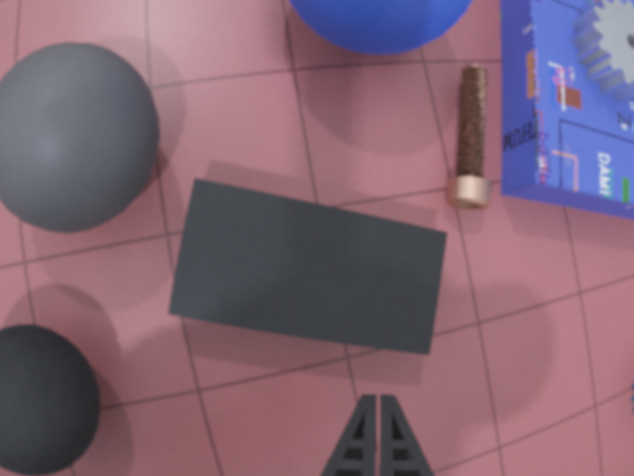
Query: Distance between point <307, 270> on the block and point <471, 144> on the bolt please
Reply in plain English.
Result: That's roughly 2.9 inches.
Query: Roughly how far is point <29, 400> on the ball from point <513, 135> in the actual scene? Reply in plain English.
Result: About 6.9 inches apart.
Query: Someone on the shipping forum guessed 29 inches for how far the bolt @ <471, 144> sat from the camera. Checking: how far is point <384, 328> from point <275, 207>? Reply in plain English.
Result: Straight line: 1.8 inches.
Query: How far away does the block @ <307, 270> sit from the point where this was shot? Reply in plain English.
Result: It's roughly 5.5 inches from the lens.
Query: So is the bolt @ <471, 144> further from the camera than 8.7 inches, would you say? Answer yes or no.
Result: no
